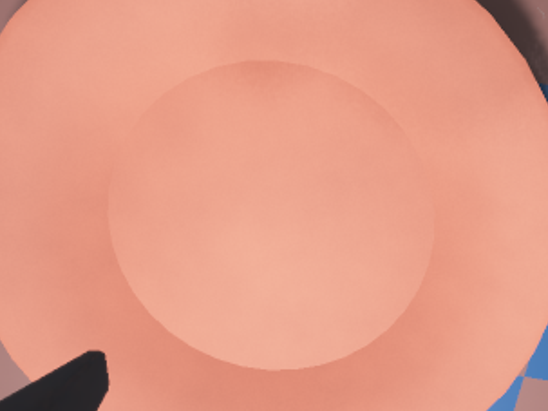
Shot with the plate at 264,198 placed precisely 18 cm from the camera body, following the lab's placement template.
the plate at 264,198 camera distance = 18 cm
